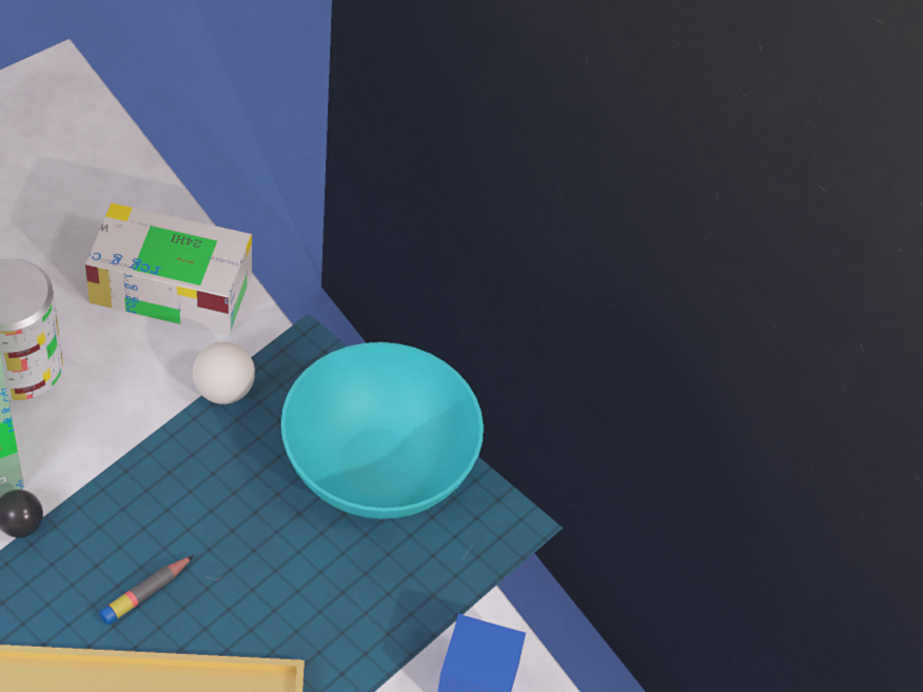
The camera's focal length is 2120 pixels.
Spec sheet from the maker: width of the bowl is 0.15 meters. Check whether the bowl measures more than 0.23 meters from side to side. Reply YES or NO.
NO
